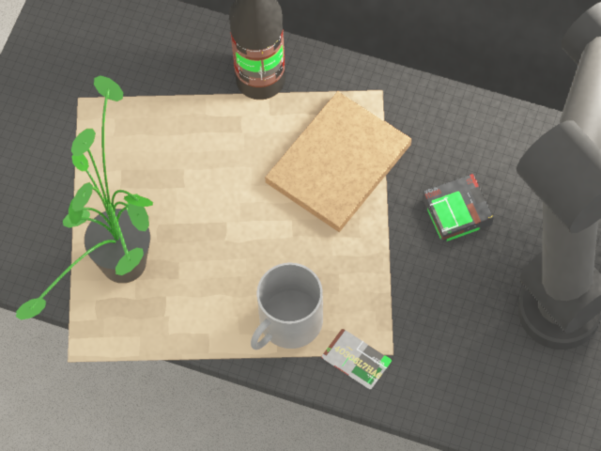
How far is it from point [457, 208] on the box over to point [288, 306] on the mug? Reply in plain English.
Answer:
roughly 0.29 meters
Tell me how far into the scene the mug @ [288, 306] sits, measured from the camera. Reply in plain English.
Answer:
It's roughly 2.61 meters from the lens.
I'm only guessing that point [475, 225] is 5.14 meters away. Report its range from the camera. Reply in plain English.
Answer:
It's roughly 2.64 meters from the lens.
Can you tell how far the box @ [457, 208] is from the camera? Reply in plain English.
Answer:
The depth is 2.64 meters.
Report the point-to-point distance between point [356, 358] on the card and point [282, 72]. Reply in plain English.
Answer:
Looks like 0.45 meters.
